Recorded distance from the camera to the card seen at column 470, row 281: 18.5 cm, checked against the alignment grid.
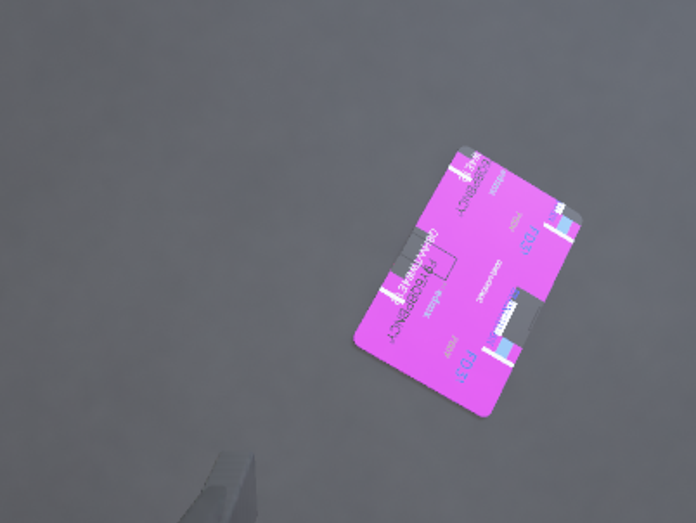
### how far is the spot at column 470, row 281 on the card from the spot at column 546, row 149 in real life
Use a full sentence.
The straight-line distance between the spot at column 470, row 281 on the card and the spot at column 546, row 149 is 4.8 cm.

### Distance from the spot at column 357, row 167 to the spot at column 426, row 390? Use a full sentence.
The 3D distance between the spot at column 426, row 390 and the spot at column 357, row 167 comes to 6.4 cm.

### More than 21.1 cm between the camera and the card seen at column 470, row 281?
no

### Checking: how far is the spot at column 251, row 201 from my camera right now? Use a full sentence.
The spot at column 251, row 201 has a depth from the camera of 18.4 cm.

